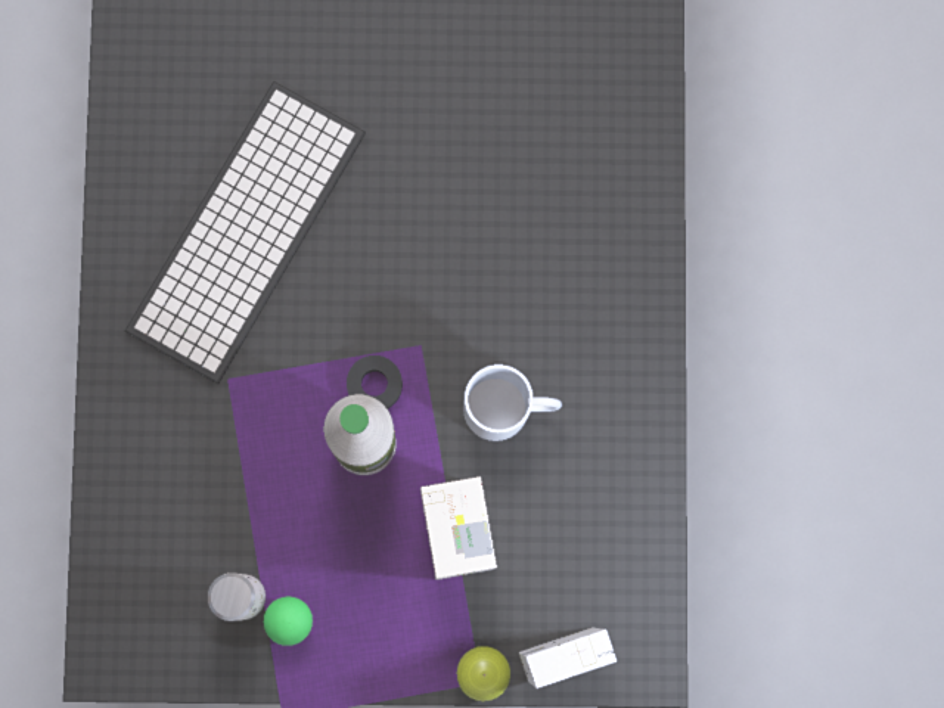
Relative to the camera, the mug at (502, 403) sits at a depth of 2.16 meters.
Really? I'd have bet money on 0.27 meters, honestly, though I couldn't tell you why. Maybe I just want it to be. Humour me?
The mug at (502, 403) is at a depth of 2.16 meters.
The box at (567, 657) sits 1.97 meters from the camera.
